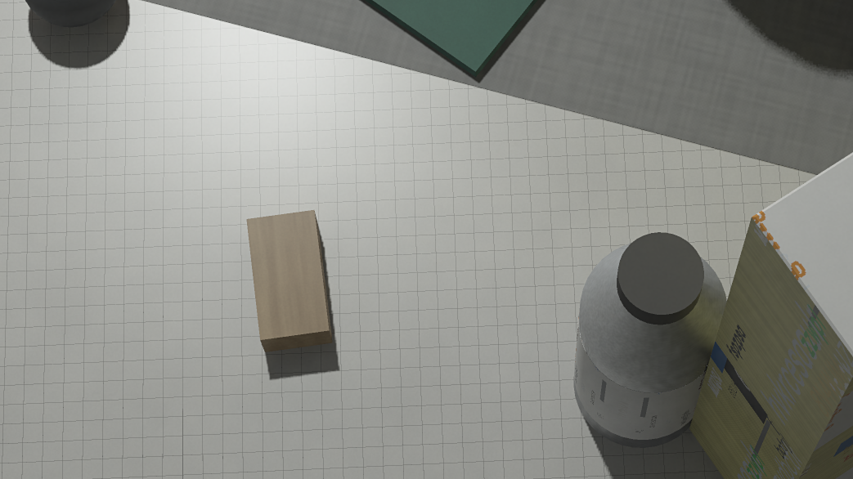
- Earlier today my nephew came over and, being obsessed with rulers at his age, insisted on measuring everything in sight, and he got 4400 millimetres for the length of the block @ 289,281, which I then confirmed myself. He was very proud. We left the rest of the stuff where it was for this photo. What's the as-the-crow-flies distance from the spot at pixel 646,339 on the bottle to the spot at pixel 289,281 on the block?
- 185 millimetres
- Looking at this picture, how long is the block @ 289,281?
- 4400 millimetres can't be right. It looks like about 55 millimetres.
